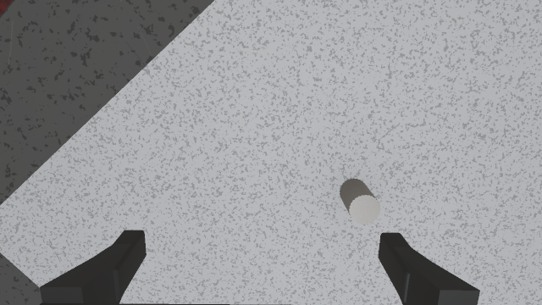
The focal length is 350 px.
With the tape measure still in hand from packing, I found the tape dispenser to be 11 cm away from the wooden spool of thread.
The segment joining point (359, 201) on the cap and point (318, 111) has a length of 5 cm.
